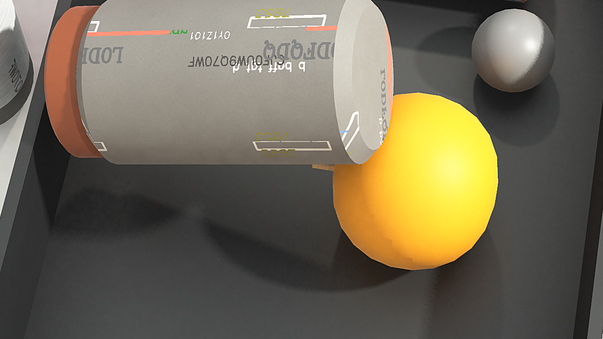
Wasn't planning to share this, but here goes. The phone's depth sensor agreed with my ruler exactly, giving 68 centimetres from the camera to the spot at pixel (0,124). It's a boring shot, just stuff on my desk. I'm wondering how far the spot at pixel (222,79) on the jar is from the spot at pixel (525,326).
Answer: 15.2 centimetres
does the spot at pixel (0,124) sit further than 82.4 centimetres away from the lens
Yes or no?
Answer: no
